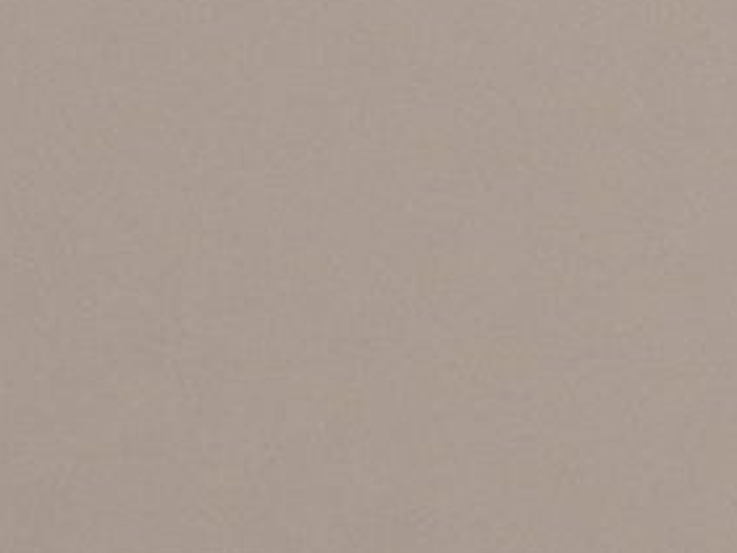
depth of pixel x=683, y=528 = 51.9 centimetres
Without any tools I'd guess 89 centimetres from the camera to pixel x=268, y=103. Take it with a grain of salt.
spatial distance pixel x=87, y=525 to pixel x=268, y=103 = 4.6 centimetres
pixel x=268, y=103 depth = 45.7 centimetres
